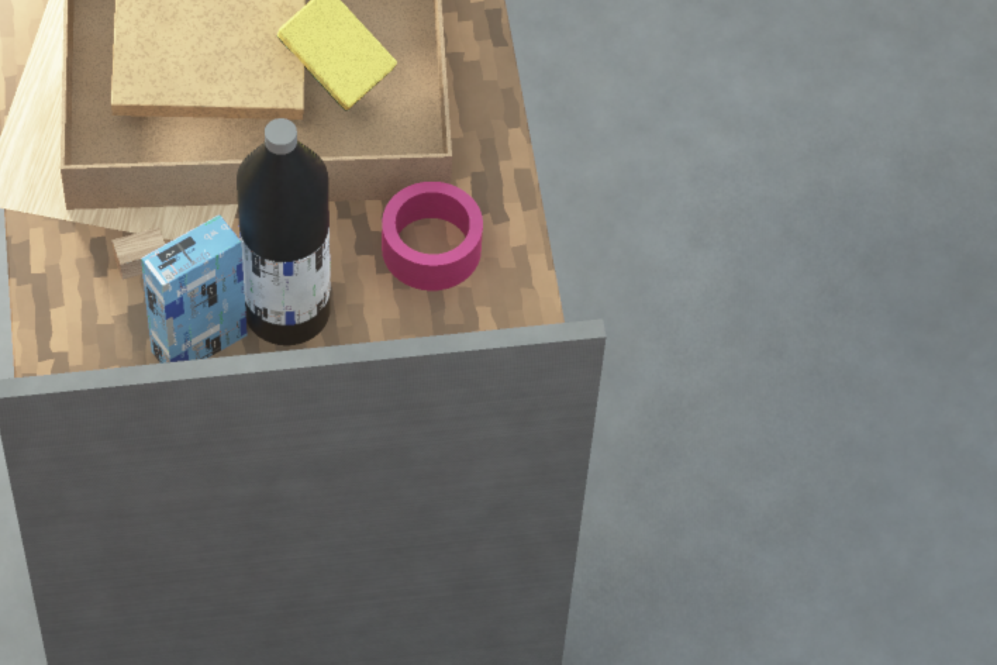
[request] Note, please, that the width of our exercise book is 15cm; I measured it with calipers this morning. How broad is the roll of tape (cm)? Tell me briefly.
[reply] Just about 10cm.
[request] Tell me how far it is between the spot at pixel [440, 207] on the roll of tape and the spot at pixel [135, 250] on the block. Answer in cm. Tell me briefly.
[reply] About 32cm apart.
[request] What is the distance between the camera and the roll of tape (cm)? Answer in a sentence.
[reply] That's 302cm.
